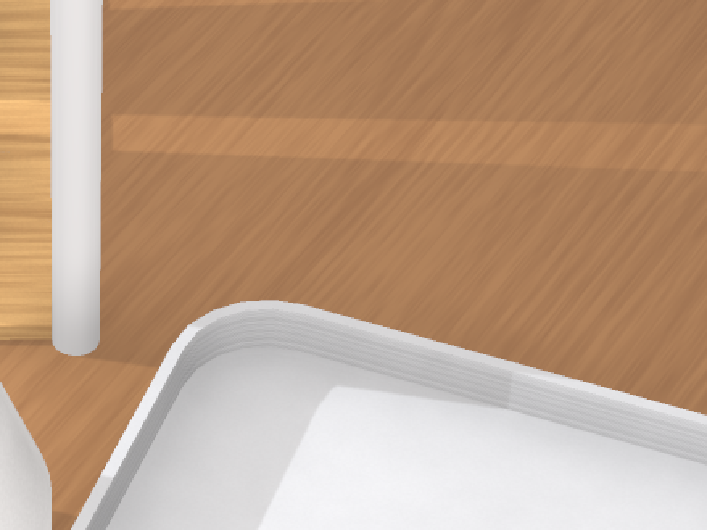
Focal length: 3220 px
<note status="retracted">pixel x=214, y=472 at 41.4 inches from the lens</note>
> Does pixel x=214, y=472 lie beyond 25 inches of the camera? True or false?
true
